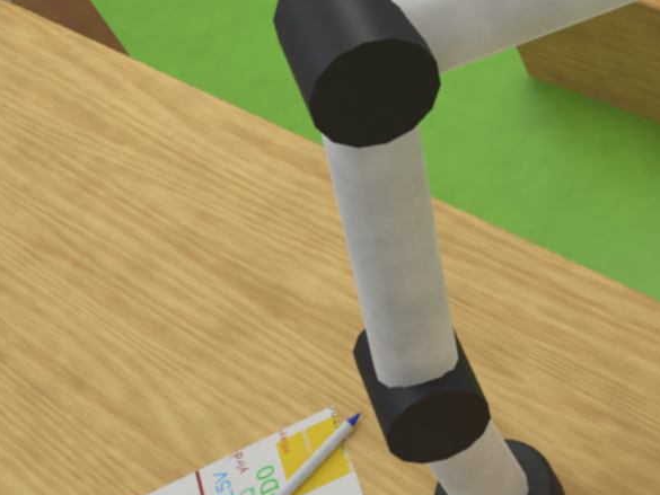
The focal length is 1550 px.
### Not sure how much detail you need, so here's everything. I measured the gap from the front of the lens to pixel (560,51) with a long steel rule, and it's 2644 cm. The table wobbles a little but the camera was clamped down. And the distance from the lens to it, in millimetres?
It looks closer to 2644mm, so I'd double-check that 2644 cm.

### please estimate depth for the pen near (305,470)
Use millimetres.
About 1268mm.

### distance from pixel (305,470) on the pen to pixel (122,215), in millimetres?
About 405mm.

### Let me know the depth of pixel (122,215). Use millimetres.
About 1555mm.

